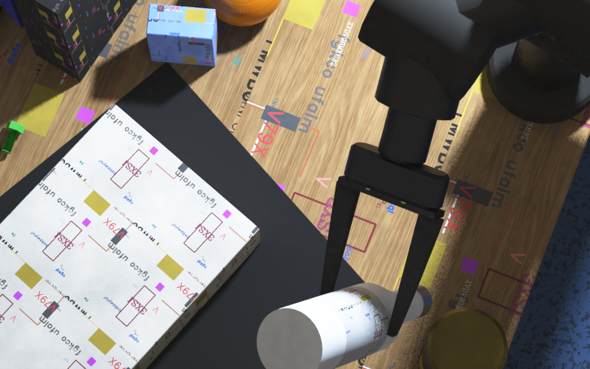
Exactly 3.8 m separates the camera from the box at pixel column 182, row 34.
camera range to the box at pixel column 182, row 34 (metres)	3.8
